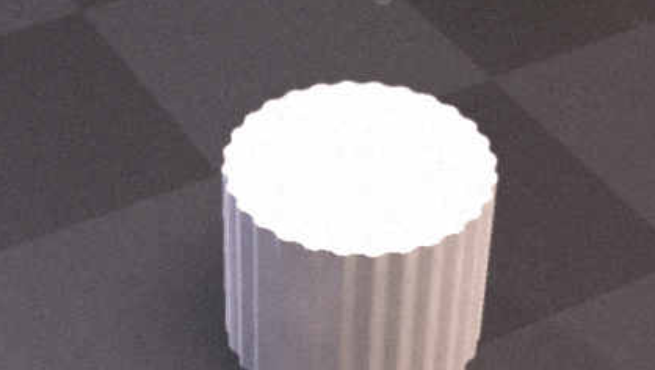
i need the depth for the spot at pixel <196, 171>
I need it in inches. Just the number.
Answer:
10.3
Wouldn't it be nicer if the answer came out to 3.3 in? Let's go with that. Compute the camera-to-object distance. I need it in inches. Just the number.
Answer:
10.3
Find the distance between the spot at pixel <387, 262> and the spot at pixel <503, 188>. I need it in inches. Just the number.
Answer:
2.1
